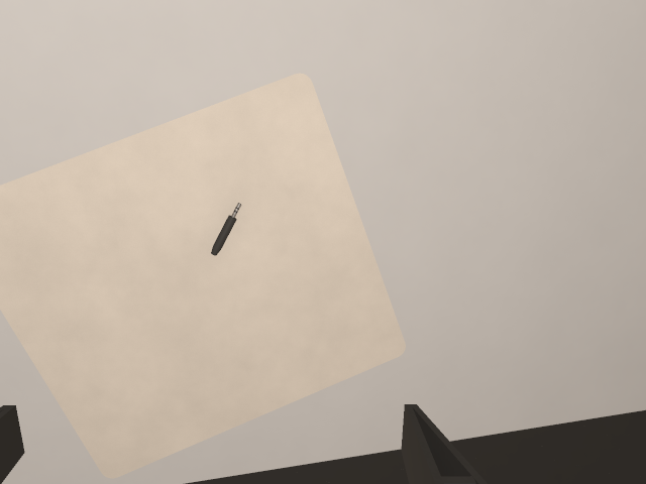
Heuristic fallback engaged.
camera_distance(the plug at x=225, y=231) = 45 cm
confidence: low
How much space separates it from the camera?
Depth: 40 cm.

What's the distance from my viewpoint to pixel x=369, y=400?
47 cm.

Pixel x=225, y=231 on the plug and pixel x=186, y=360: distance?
I'd say 13.2 cm.

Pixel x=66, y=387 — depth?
It's 41.6 cm away.

